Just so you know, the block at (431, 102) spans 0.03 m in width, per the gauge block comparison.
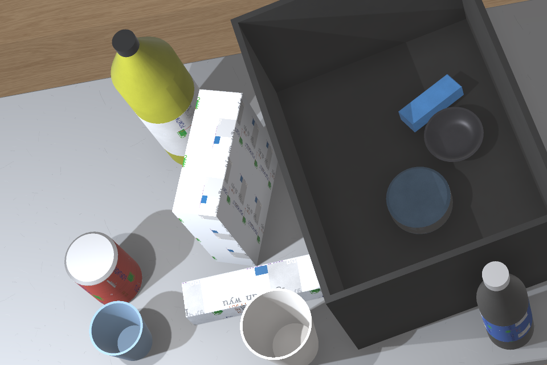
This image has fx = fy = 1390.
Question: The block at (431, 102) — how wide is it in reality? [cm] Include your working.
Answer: Actual size = 3.0 cm (given)
There's nothing to calculate: the width is 3.0 cm.
